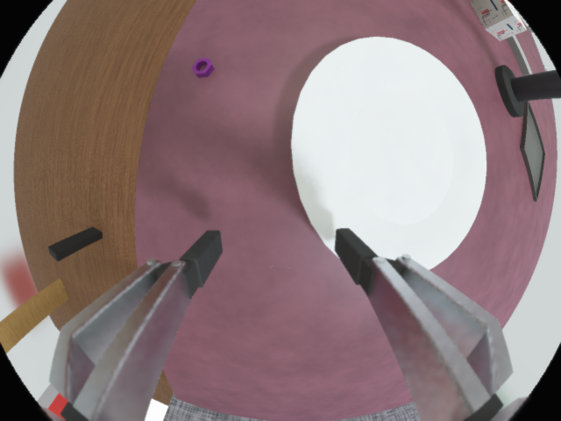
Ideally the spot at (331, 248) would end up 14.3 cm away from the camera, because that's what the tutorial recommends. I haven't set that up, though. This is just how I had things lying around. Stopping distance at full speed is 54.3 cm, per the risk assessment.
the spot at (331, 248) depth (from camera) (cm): 13.8
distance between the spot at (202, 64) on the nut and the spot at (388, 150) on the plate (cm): 17.6
